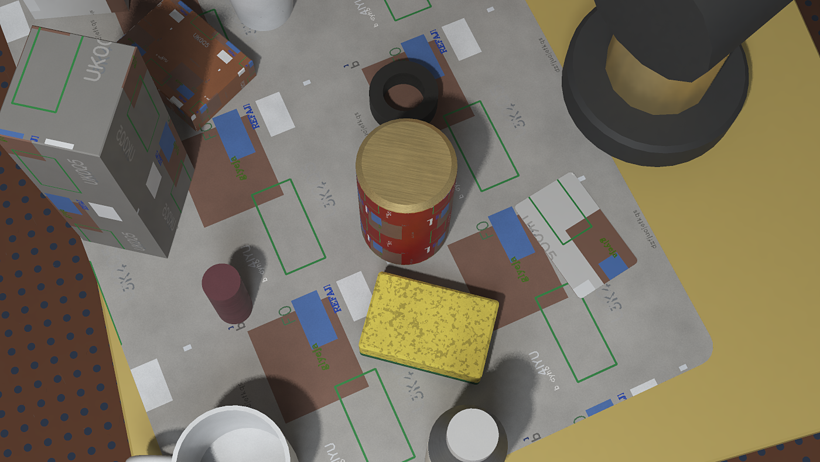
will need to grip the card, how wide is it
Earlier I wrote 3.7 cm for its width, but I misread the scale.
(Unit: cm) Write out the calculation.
Distance from the camera ≈ 81.7 cm
Edges: (548, 254), (603, 214)
Apparent size = √((603 - 548)² + (254 - 214)²) = 68 px
Focal length ≈ 1090 px
Physical size = distance from the camera · apparent size / focal length = 81.7 · 68 / 1090 = 5.1 cm
